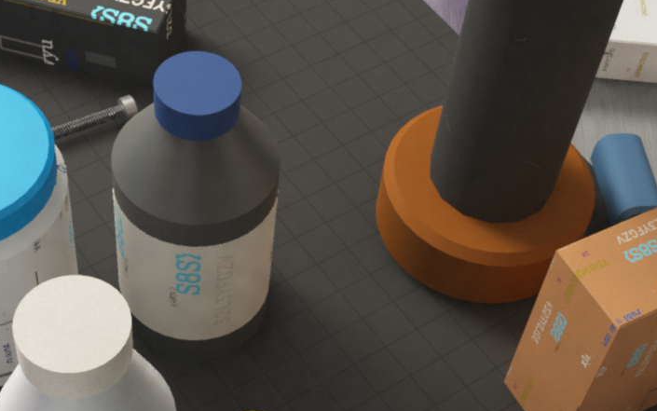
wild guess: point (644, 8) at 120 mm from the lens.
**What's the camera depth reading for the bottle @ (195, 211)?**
446 mm.

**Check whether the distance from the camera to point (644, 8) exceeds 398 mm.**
Yep.

